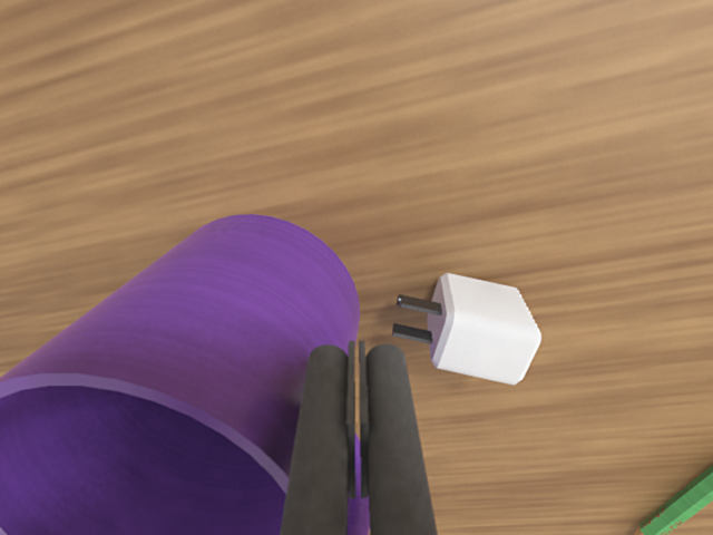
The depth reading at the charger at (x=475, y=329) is 13.1 centimetres.
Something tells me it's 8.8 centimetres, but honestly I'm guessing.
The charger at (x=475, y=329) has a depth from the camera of 13.1 centimetres.
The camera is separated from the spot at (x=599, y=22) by 12.1 centimetres.
